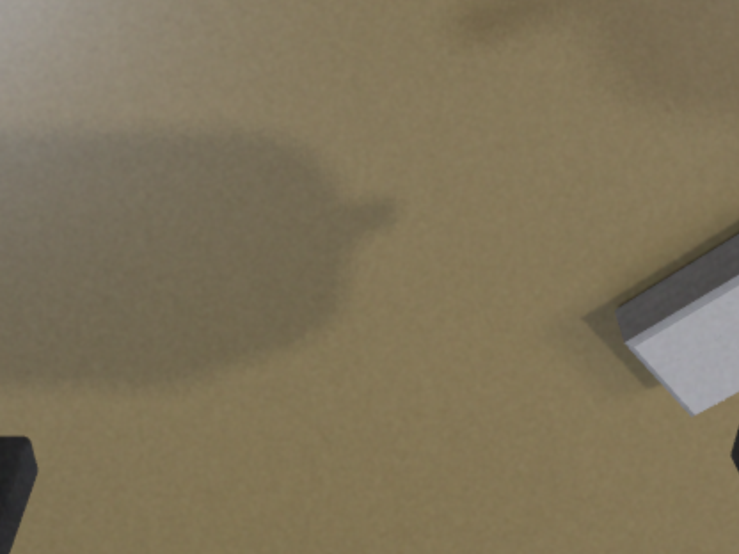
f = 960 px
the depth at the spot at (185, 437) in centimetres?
27.3
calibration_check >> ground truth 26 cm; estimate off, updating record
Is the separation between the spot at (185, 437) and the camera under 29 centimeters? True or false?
true
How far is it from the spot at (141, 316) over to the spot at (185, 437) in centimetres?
4.1
